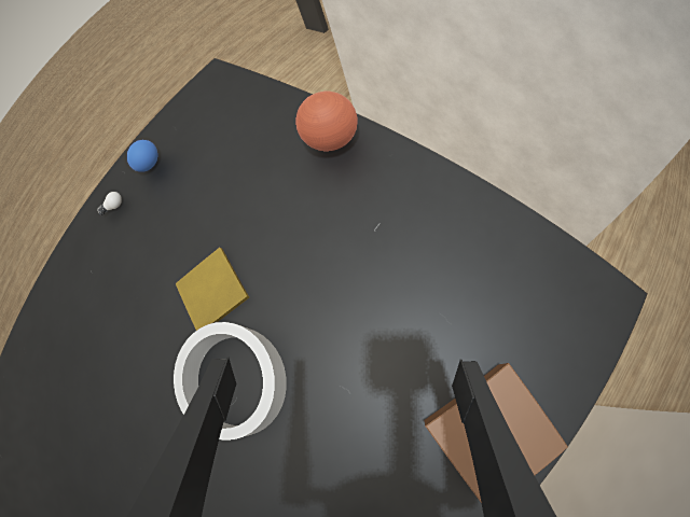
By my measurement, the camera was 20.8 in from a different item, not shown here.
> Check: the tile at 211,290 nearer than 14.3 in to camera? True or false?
True
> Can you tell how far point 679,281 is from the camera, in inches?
27.5 in
